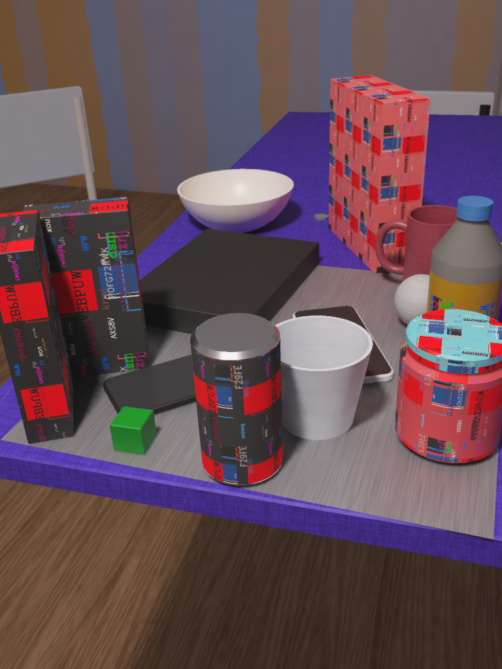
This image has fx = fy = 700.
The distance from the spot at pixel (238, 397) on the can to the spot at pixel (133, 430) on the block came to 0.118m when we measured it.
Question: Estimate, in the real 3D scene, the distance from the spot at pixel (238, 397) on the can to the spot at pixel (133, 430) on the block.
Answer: From what you told me, 0.118m.

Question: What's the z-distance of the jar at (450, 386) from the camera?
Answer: 0.515m from the camera.

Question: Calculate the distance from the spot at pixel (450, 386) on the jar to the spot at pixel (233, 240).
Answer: Straight line: 0.456m.

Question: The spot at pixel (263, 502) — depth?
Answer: It's 0.533m away.

